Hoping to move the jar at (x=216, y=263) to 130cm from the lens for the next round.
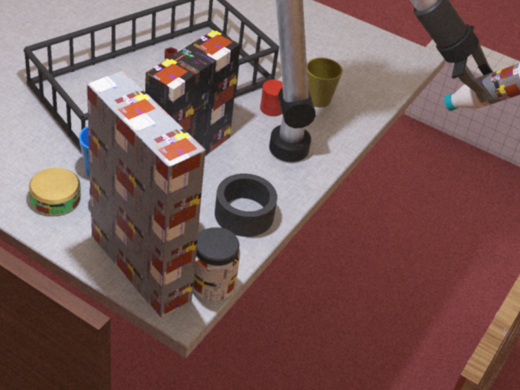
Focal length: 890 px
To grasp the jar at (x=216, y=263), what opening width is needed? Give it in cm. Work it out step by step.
Depth ~ 130.6 cm
Edges: (195, 262), (238, 266)
Size in pixels = sqrt((238 - 195)**2 + (266 - 262)**2) = 43 px
Actual size = depth * size in pixels / focal length = 130.6 * 43 / 890 = 6.3 cm
